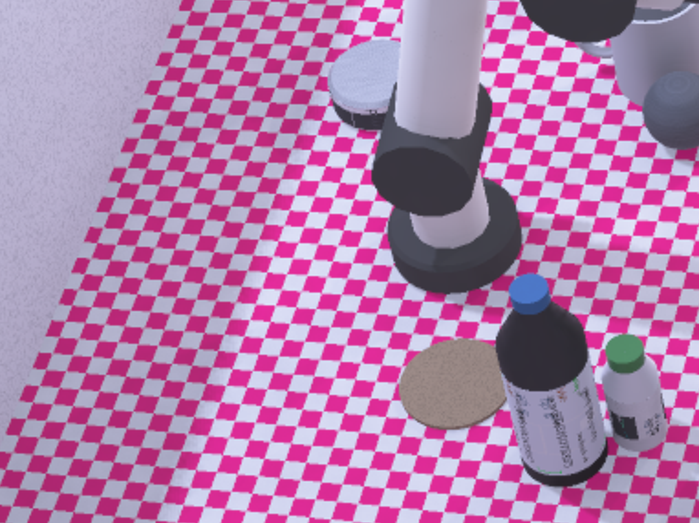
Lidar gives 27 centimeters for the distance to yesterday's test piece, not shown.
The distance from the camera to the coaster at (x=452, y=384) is 288 centimeters.
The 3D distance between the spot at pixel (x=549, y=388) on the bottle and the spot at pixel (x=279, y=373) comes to 31 centimeters.
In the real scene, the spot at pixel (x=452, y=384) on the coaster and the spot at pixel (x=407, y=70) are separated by 27 centimeters, point to point.
